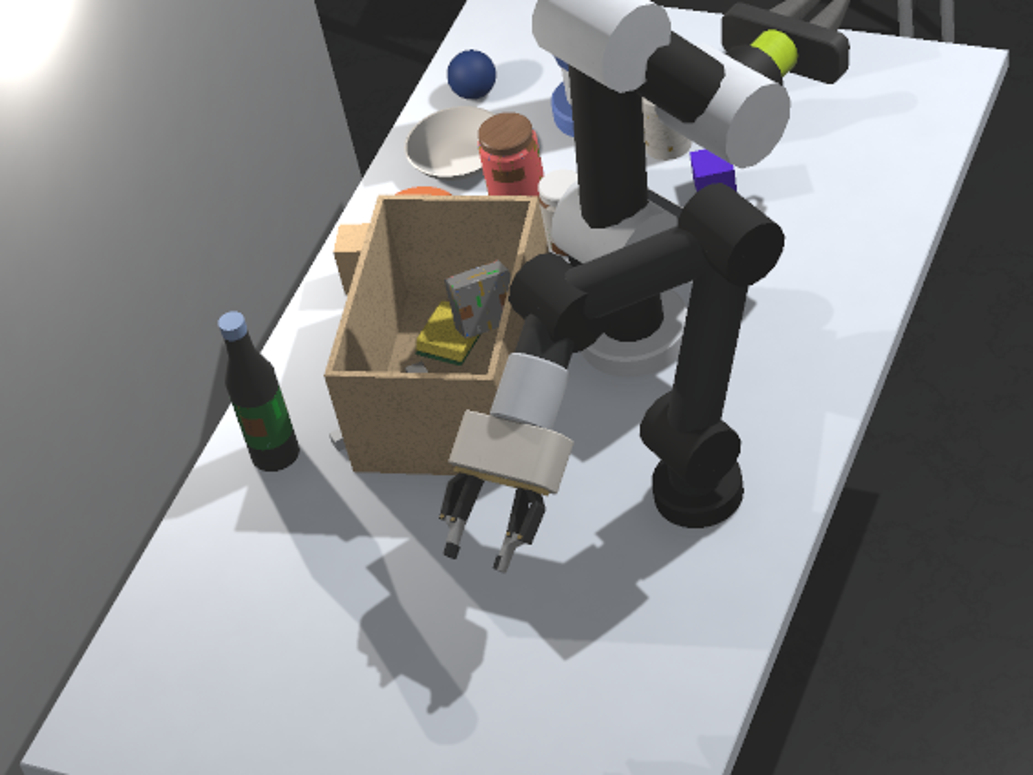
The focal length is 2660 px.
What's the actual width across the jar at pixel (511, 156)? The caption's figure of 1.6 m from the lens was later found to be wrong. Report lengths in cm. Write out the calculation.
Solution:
Depth ≈ 334.0 cm
Opposite edges: (481, 162), (538, 151)
Span in the image = √((538 - 481)² + (162 - 151)²) = 58 px
Actual span = depth · span in the image / focal length = 334.0 · 58 / 2660 = 7.3 cm
